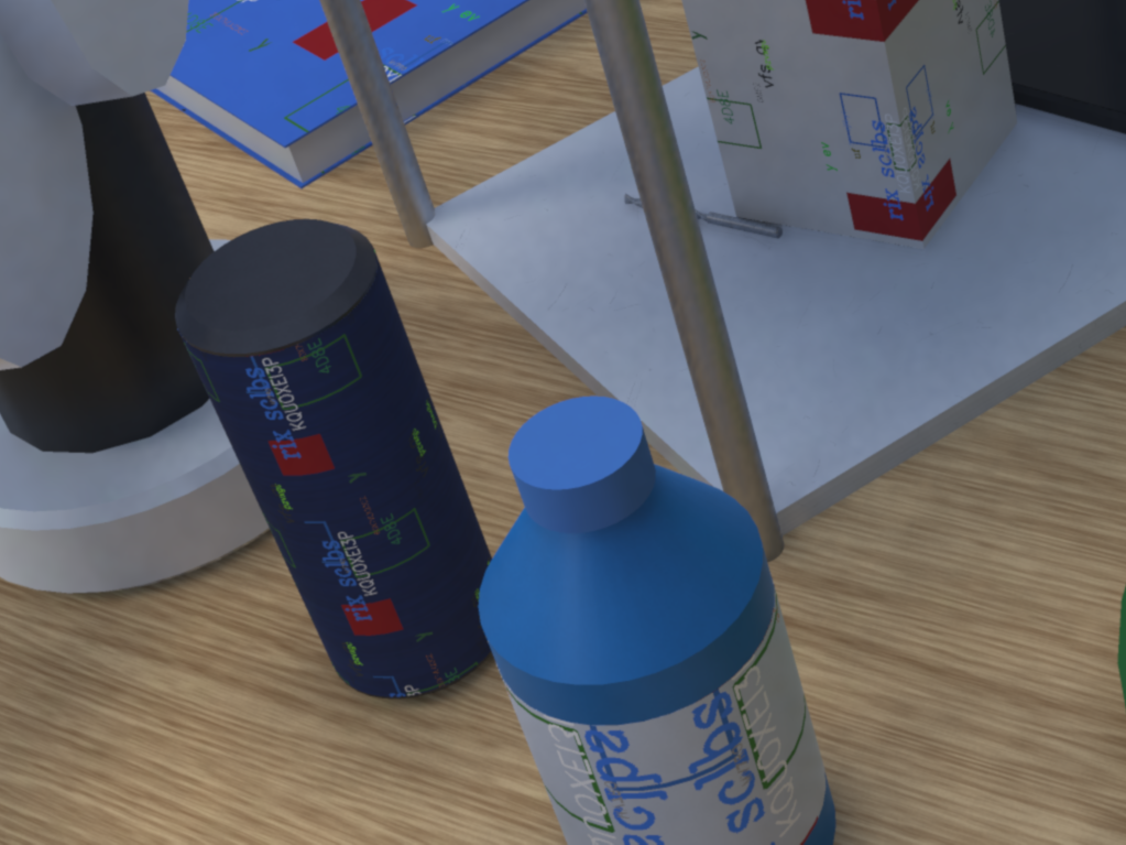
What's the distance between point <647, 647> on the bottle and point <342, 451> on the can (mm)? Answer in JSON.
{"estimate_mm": 121}
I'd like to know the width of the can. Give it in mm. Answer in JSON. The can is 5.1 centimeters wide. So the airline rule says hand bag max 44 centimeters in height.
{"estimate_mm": 51}
